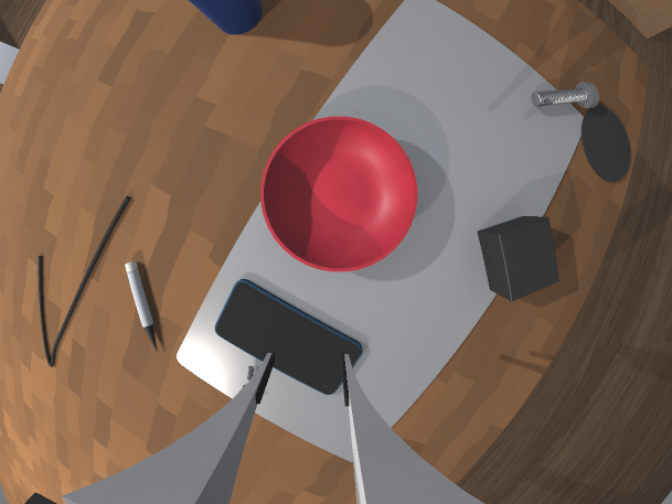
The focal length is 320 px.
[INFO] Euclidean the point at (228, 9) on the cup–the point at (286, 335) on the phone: 0.31 m
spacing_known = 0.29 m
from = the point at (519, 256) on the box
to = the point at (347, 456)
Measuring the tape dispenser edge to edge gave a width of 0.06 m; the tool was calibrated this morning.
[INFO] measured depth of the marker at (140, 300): 0.3 m
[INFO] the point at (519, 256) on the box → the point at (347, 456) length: 0.29 m
